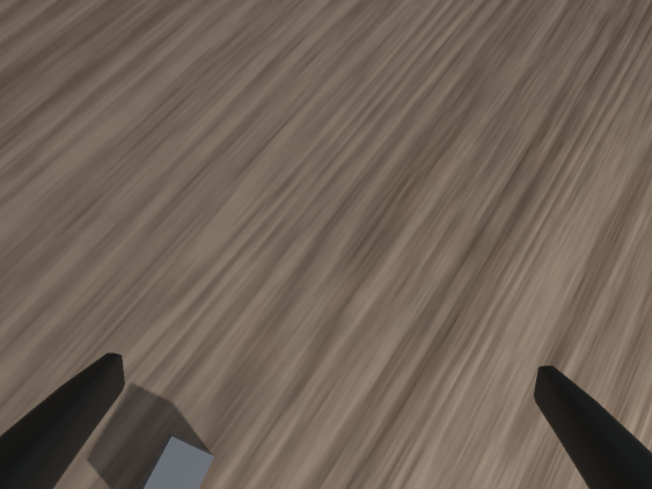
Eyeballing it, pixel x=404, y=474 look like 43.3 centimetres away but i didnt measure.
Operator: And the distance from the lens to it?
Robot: I'd say 31.6 centimetres.
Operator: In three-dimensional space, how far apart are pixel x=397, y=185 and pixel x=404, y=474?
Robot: Approximately 18.3 centimetres.
